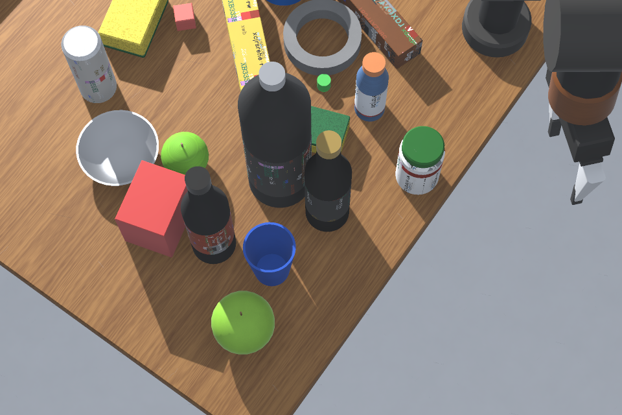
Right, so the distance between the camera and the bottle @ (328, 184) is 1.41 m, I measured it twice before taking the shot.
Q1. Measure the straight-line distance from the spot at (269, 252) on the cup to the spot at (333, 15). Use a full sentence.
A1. The 3D distance between the spot at (269, 252) on the cup and the spot at (333, 15) comes to 0.37 m.

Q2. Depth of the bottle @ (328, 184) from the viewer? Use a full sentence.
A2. The camera depth at the bottle @ (328, 184) is 1.41 m.

